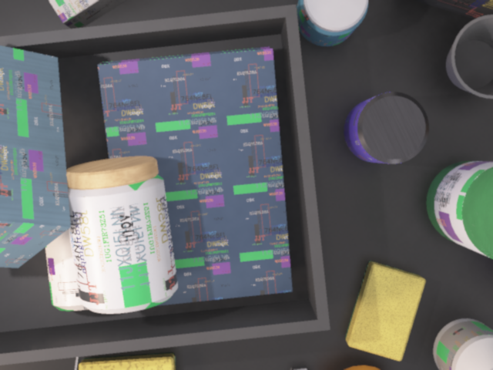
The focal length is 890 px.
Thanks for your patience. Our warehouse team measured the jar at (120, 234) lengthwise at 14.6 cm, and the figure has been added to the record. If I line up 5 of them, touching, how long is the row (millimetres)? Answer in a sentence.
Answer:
That comes to 730 mm.
